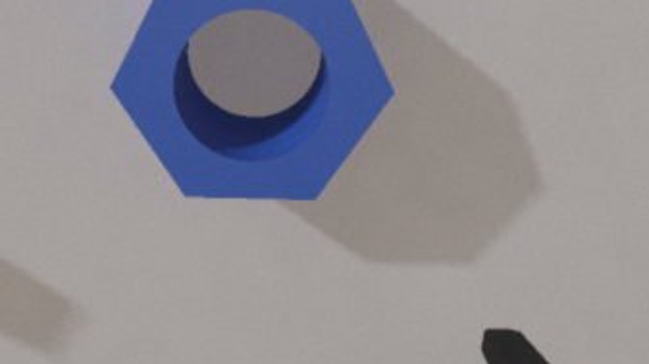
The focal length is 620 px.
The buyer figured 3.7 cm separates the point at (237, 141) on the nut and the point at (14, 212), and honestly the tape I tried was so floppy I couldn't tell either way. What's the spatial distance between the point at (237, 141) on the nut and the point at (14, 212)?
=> The distance is about 4.6 cm.
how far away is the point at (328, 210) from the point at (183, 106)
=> approx 3.5 cm
